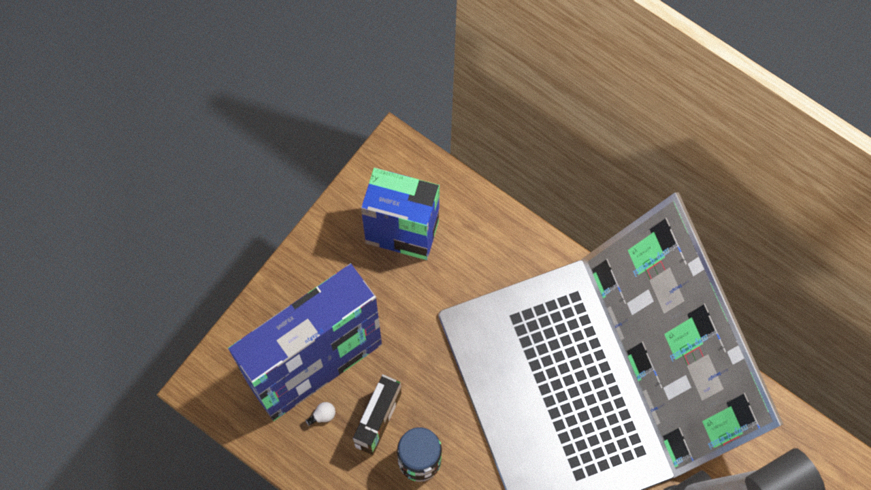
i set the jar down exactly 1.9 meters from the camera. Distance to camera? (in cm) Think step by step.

Depth = 190.0 cm (given)
No estimate is needed, so the answer is 190.0 cm.
